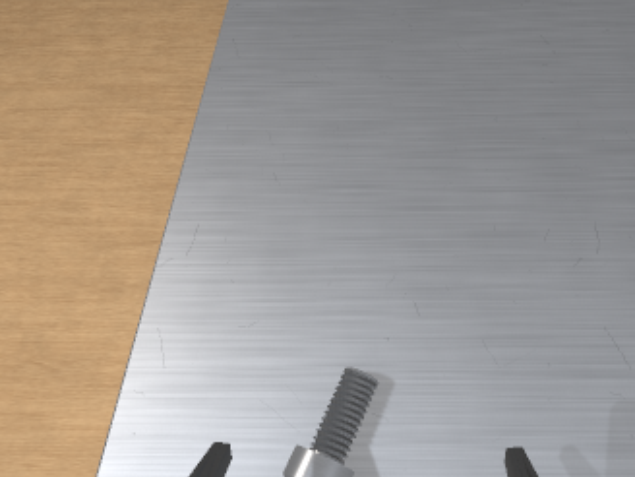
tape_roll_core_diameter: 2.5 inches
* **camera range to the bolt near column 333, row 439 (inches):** 7.4
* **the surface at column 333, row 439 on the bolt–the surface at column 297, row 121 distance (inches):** 7.3
